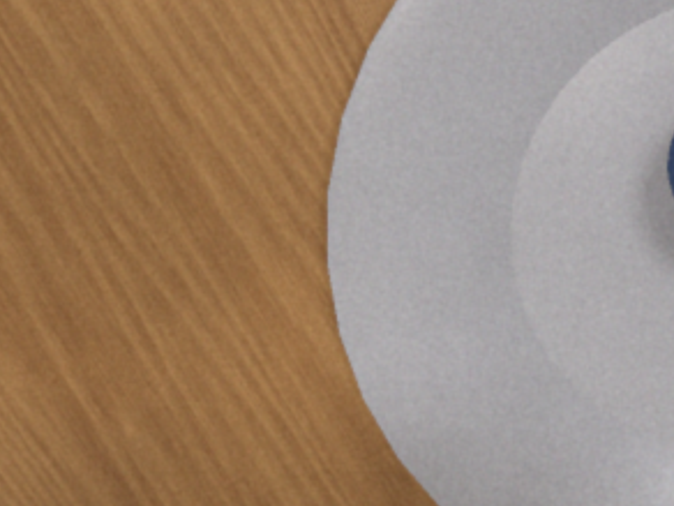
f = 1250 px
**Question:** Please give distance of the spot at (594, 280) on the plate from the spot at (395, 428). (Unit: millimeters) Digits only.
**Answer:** 56

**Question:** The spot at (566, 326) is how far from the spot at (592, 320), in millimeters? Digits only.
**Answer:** 6

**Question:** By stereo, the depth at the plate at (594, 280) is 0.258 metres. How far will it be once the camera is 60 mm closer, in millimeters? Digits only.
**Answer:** 198

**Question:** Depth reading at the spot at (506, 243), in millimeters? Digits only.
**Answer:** 258

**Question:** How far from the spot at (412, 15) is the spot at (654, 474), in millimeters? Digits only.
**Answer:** 111

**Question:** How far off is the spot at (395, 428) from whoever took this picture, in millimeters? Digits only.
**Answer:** 261

